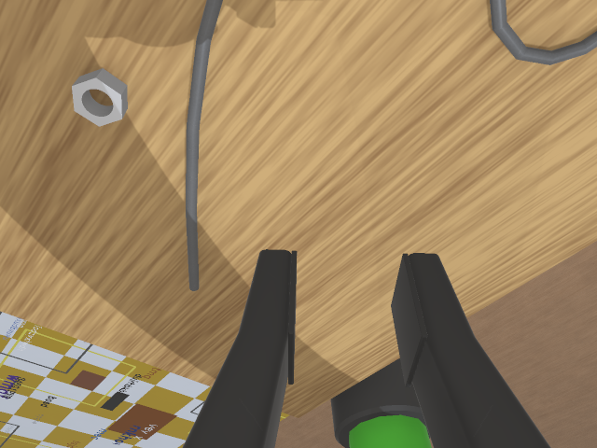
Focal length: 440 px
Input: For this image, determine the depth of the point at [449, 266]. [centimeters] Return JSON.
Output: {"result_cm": 27.6}
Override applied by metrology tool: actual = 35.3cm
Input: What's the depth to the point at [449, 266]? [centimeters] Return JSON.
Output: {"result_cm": 35.3}
